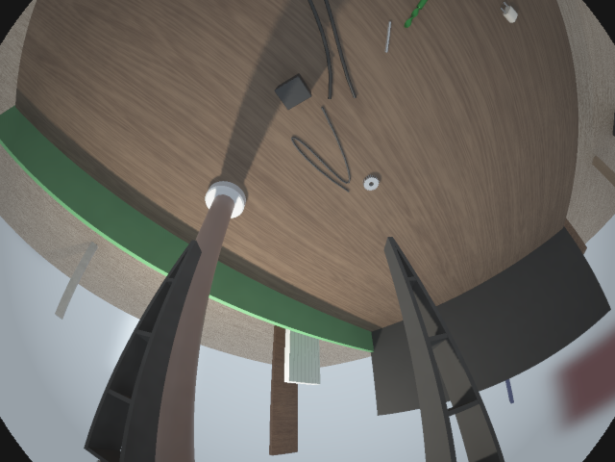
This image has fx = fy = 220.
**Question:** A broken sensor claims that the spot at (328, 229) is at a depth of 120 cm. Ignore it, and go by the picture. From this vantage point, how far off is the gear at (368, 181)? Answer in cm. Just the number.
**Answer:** 43.3

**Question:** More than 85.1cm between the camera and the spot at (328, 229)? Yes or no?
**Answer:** no

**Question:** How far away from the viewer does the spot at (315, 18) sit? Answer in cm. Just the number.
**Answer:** 22.3

